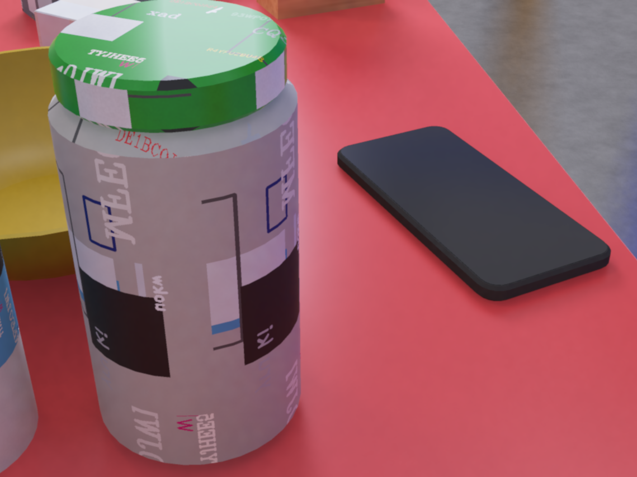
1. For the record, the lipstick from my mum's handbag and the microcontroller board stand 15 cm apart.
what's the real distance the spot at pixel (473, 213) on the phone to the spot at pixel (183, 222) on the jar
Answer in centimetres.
21.5
